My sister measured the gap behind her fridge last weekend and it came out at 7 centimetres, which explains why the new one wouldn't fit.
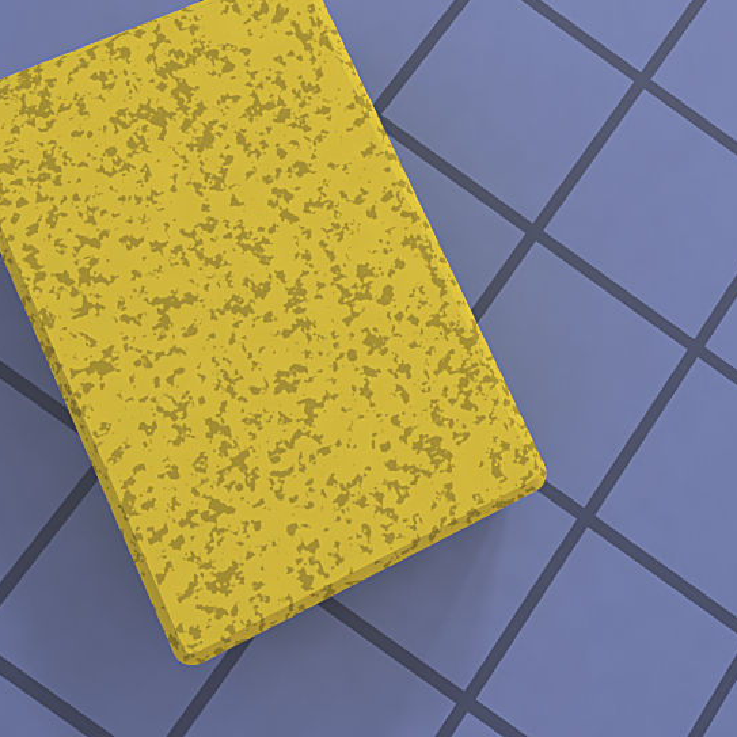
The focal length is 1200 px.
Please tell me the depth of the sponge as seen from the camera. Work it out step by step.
Actual span ~ 6.5 cm
Endpoints: (60, 387), (431, 227)
Span in the image = sqrt((431 - 60)**2 + (387 - 227)**2) = 404 px
Depth = focal length * actual span / span in the image = 1200 * 6.5 / 404 = 19.3 cm
